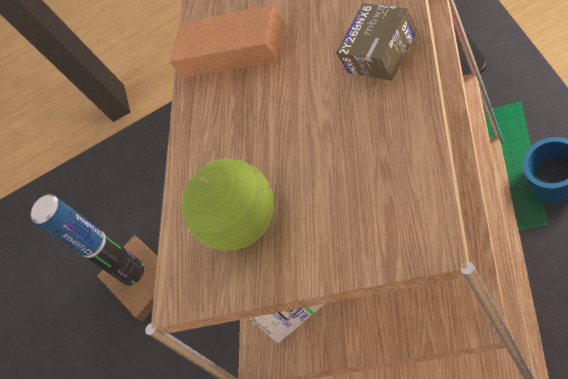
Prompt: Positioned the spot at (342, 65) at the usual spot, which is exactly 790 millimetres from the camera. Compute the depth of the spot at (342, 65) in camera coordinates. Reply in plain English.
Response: That's 790 millimetres.

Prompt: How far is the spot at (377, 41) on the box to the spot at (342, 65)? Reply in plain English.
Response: It comes to 62 millimetres.

